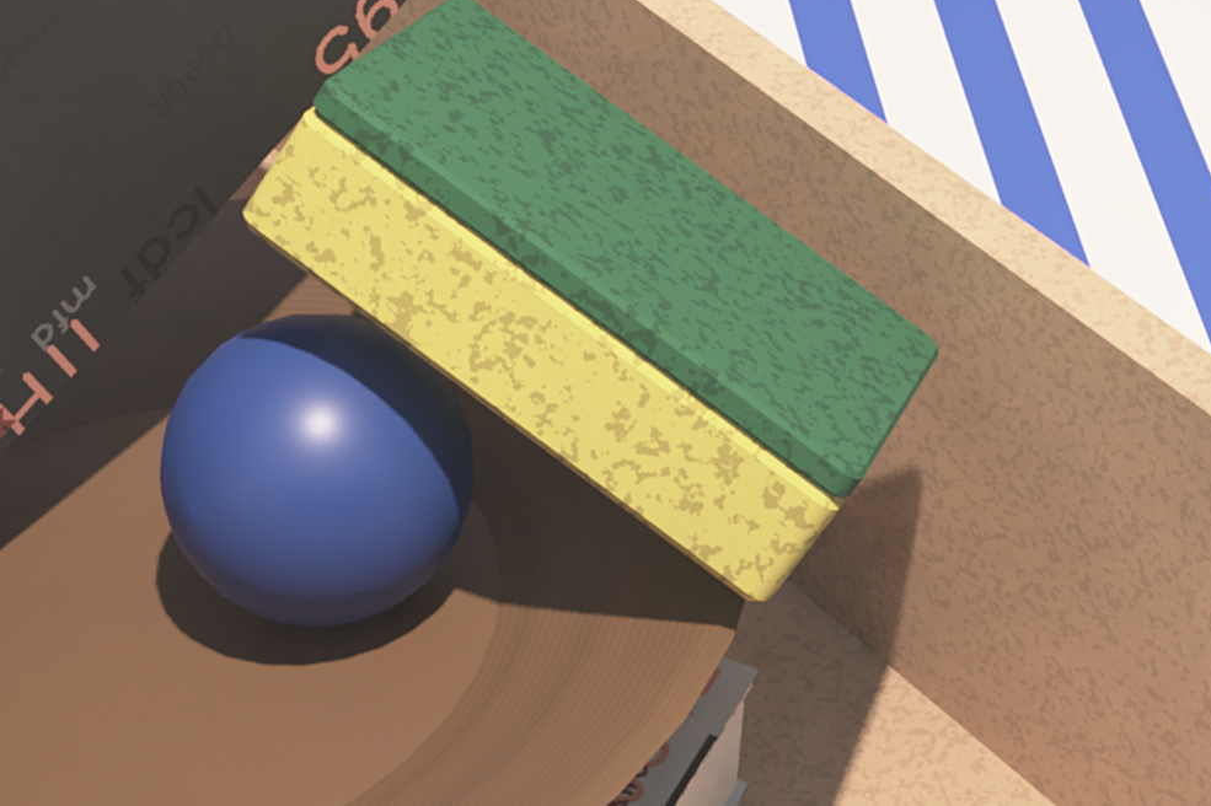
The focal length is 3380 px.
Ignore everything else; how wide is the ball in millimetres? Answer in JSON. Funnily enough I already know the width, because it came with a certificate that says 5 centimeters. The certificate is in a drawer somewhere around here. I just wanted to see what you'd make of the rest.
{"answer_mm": 50}
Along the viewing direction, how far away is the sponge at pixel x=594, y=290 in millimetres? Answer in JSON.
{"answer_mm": 504}
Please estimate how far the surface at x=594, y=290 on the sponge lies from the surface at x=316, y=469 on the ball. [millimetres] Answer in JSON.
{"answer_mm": 56}
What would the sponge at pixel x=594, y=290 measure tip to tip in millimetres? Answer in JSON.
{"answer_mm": 100}
